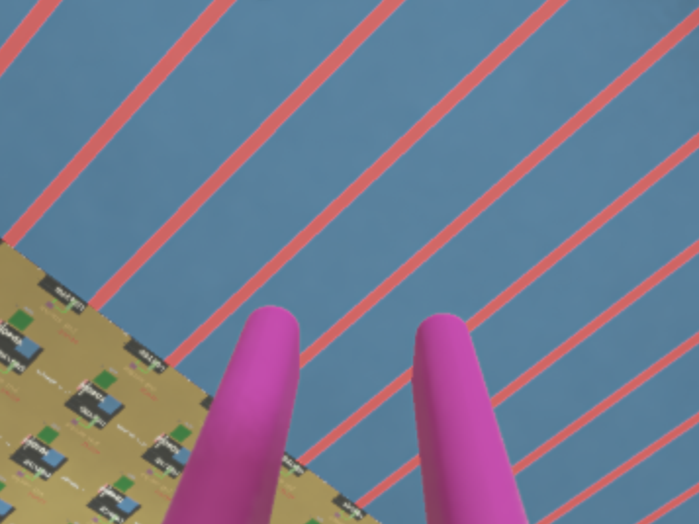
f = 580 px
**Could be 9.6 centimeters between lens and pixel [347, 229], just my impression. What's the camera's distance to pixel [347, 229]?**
32.8 centimeters

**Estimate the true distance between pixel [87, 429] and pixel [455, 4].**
144.9 centimeters

